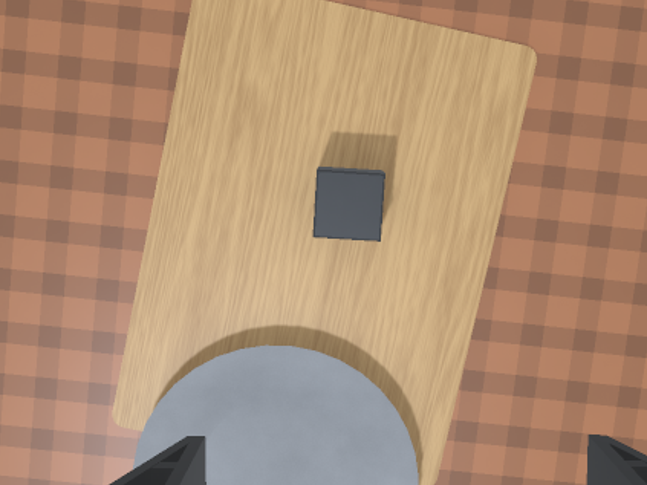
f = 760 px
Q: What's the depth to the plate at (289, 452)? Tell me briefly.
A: The depth is 0.489 m.
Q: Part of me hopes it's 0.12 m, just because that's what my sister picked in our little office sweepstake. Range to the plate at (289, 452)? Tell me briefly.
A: The plate at (289, 452) sits about 0.489 m away.
